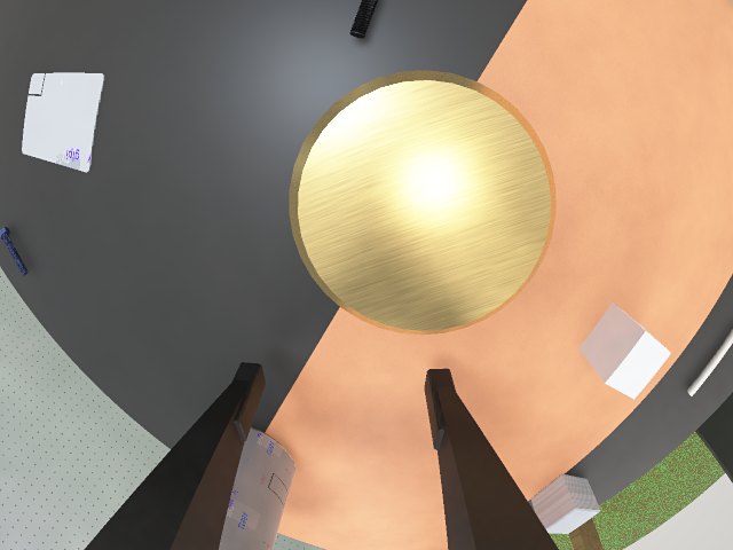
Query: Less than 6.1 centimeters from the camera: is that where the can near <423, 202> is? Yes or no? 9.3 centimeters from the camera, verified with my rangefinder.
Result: no
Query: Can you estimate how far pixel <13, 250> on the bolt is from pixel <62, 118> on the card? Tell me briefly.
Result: Pixel <62, 118> on the card and pixel <13, 250> on the bolt are 11.8 centimeters apart.
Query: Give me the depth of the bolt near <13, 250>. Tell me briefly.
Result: Measured from the camera, the bolt near <13, 250> is 14.9 centimeters away.
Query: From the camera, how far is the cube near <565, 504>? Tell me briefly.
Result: The camera sees the cube near <565, 504> at a depth of 16.2 centimeters.
